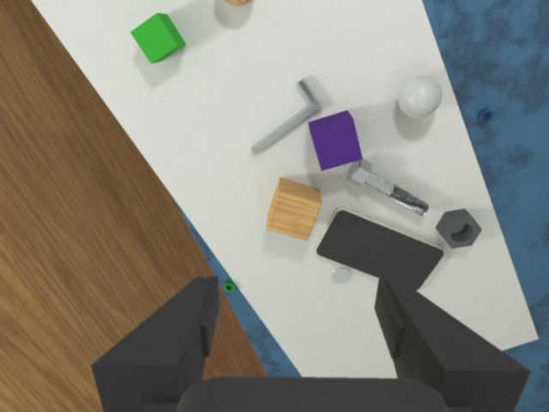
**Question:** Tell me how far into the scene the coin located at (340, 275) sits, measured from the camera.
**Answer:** 0.474 meters

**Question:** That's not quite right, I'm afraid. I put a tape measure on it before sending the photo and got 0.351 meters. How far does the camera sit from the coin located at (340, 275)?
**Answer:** 0.351 meters

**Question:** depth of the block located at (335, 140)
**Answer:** 0.266 meters

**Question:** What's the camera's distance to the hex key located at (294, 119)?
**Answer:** 0.286 meters

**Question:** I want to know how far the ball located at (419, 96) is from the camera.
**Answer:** 0.253 meters

